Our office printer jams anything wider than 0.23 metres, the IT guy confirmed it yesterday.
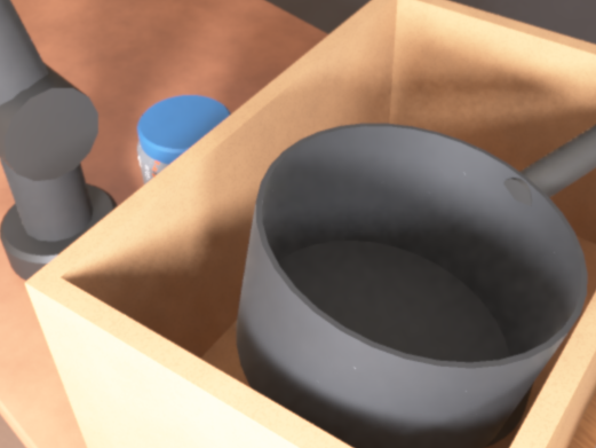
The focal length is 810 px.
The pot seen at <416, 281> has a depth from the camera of 0.51 metres.
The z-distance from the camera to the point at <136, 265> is 0.48 metres.
